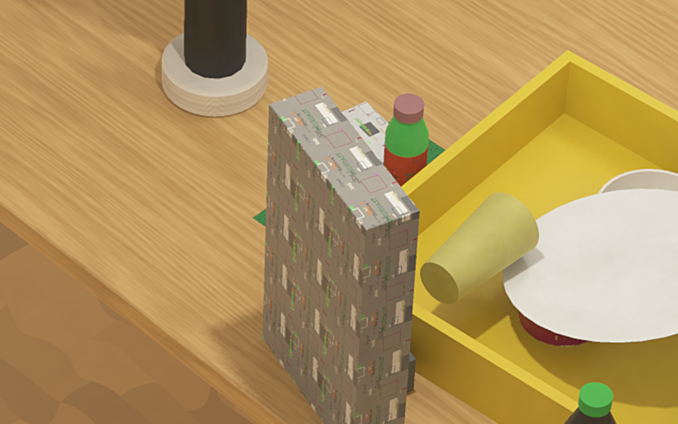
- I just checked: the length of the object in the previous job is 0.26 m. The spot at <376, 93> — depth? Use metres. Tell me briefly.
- The camera sees the spot at <376, 93> at a depth of 3.51 m.
